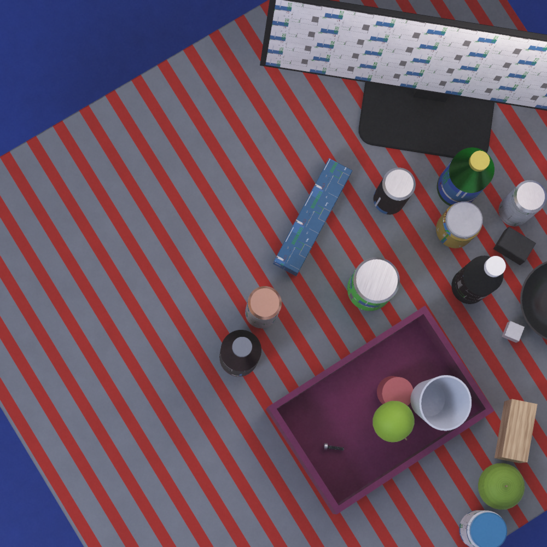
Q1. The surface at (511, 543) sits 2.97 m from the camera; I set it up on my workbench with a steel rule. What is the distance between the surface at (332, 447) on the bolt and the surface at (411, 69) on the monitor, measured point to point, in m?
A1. Taking depth into account, the surface at (332, 447) on the bolt and the surface at (411, 69) on the monitor are 0.57 m apart.

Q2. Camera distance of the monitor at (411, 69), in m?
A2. The distance between the lens and the monitor at (411, 69) is 2.25 m.

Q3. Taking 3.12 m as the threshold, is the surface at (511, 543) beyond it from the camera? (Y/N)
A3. N.

